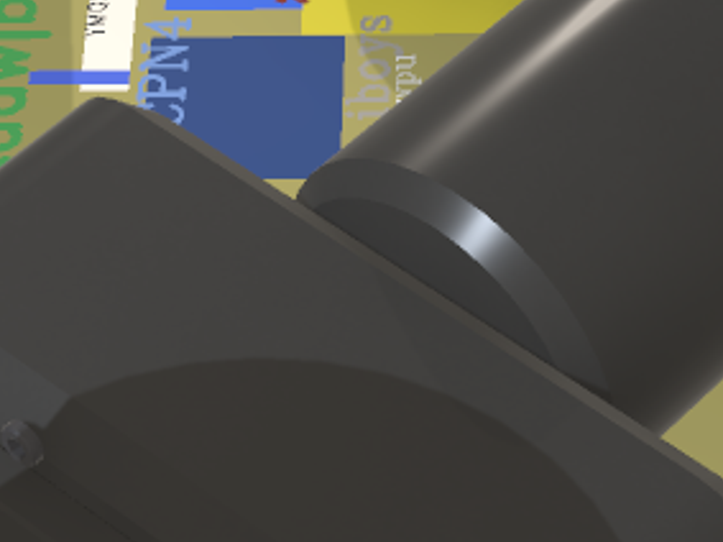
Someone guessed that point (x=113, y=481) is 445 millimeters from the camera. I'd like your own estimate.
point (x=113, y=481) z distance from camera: 413 millimeters
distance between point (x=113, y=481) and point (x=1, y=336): 21 millimeters
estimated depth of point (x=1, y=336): 422 millimeters
